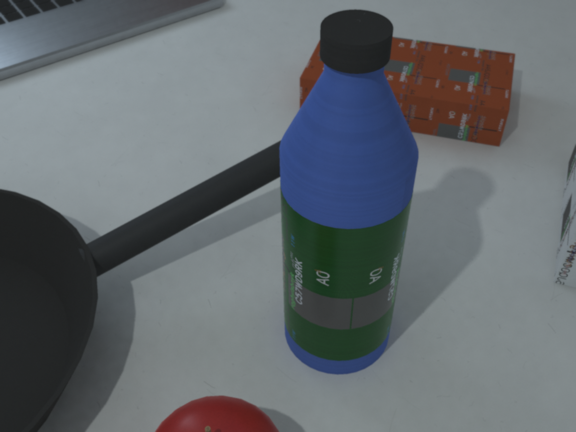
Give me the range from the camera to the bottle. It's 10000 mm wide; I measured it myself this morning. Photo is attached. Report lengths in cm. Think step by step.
10000 mm can't be right, so I'll go by the picture.
Real span ≈ 6.4 cm
Edge pixels: (280, 193), (412, 190)
Apparent span = √((412 − 280)² + (193 − 190)²) = 132 px
Focal length ≈ 650 px
Depth = focal length × real span / apparent span = 650 × 6.4 / 132 = 31.5 cm
